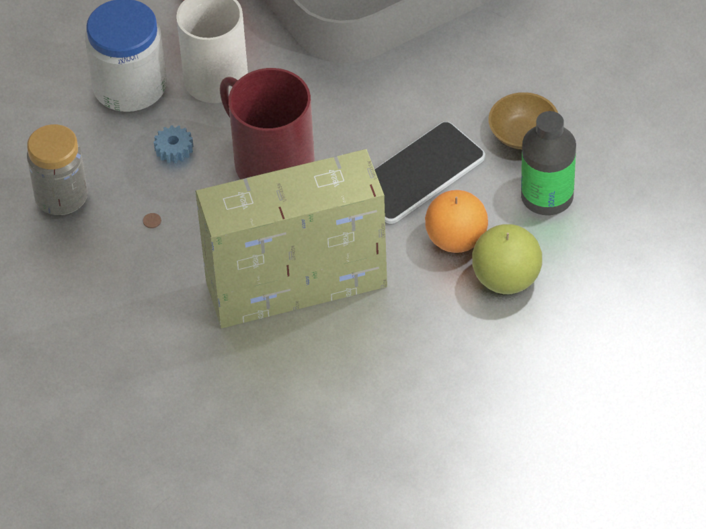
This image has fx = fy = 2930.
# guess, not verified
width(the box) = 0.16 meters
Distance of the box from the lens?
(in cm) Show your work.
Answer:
Physical span ≈ 19.7 cm
Edges: (204, 260), (383, 216)
Span in the image = √((383 − 204)² + (260 − 216)²) = 184 px
Depth = focal length × physical span / span in the image = 2930 × 19.7 / 184 = 313.7 cm
